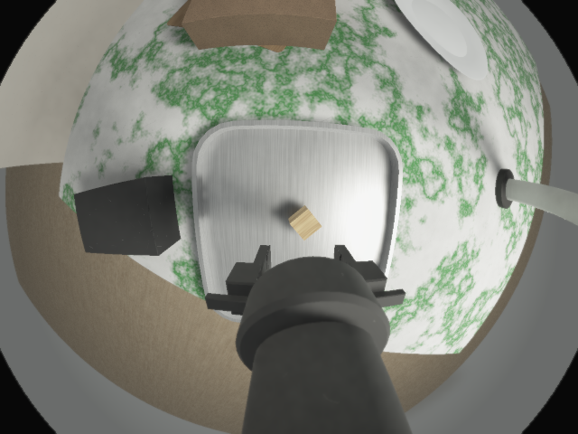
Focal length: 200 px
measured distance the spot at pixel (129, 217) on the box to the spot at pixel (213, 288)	15 centimeters.
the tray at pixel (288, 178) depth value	23 centimeters.
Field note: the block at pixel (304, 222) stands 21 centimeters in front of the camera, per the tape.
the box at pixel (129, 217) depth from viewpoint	17 centimeters.
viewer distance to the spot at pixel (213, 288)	25 centimeters.
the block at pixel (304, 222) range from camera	21 centimeters.
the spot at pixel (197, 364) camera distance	132 centimeters.
